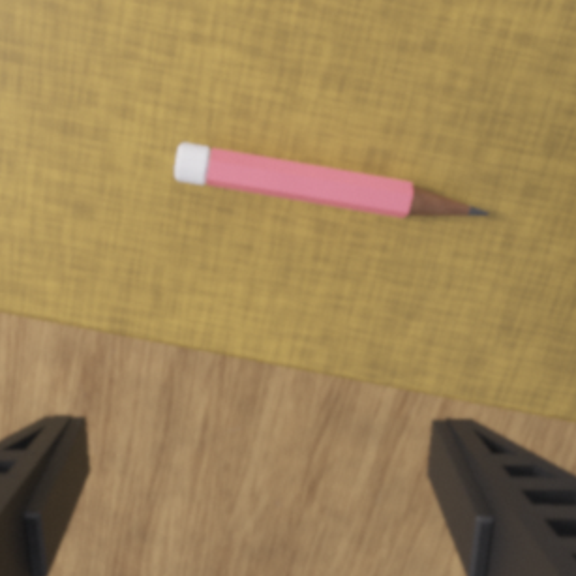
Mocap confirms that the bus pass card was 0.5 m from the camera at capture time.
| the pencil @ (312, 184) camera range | 0.22 m |
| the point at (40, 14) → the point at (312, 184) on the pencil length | 0.09 m |
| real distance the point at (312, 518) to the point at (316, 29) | 0.87 m |
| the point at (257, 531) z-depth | 1 m |
